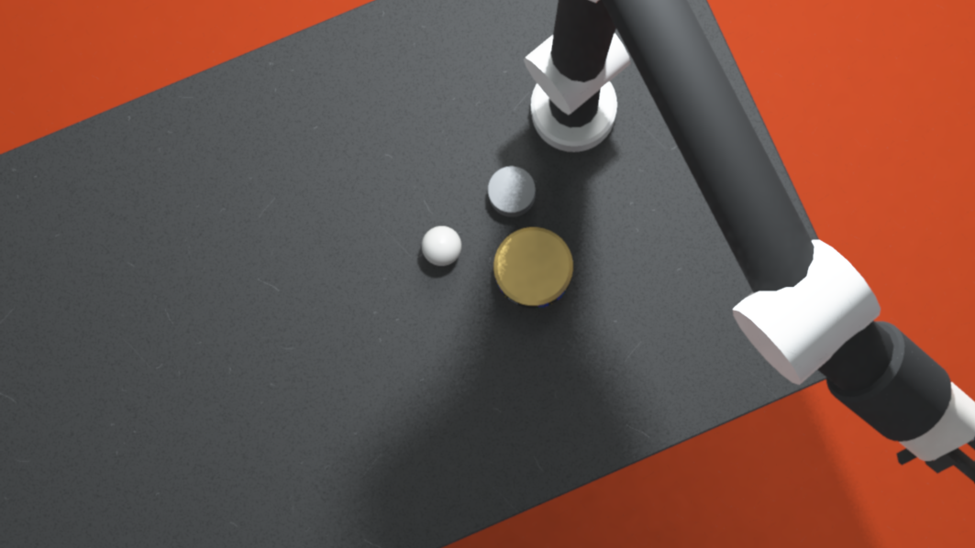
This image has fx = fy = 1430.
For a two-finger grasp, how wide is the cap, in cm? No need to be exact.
approximately 5 cm

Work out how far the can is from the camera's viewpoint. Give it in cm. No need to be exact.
approximately 153 cm

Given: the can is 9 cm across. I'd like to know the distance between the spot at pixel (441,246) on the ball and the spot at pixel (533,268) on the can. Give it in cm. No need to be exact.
approximately 11 cm

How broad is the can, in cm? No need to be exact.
9 cm

